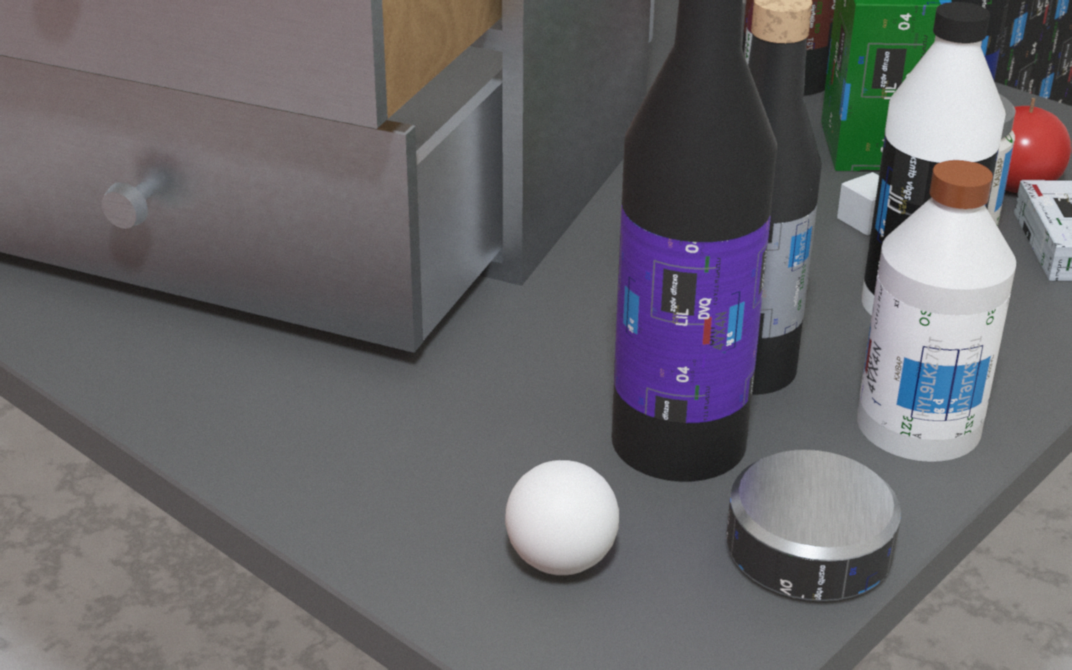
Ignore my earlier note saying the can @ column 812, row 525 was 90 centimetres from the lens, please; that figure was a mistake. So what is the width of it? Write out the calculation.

Depth ≈ 78.5 cm
Edge pixels: (729, 511), (896, 539)
Apparent size = √((896 - 729)² + (539 - 511)²) = 169 px
Focal length ≈ 1590 px
Real size = depth × apparent size / focal length = 78.5 × 169 / 1590 = 8.3 cm
